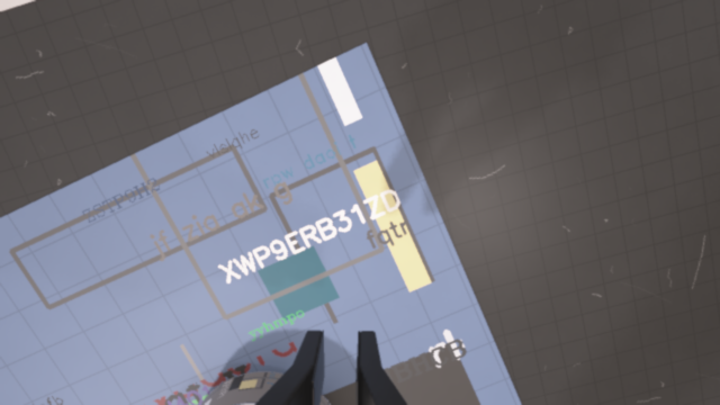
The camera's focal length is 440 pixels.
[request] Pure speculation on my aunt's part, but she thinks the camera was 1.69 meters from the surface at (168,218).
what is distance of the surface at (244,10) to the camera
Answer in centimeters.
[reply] Roughly 20.7 cm.
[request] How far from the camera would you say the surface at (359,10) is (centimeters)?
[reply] Roughly 20.7 cm.
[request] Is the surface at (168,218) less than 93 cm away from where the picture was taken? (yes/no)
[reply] Yes.
